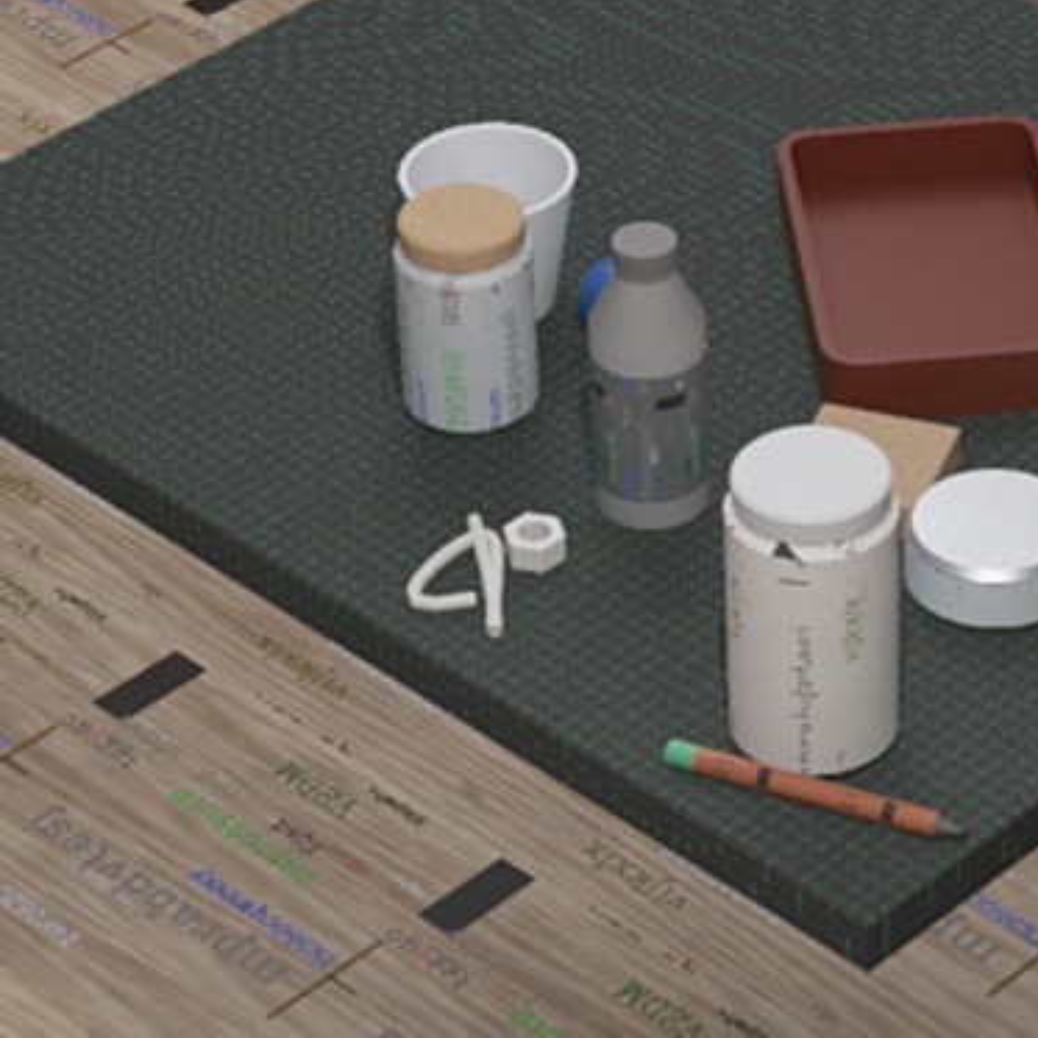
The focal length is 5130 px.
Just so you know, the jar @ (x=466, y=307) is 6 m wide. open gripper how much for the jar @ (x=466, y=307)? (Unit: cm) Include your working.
6 m can't be right, so I'll go by the picture.
Depth ≈ 246.7 cm
Opposite edges: (400, 312), (533, 305)
Apparent size = sqrt((533 - 400)^2 + (312 - 305)^2) = 133 px
Physical size = depth * apparent size / focal length = 246.7 * 133 / 5130 = 6.4 cm
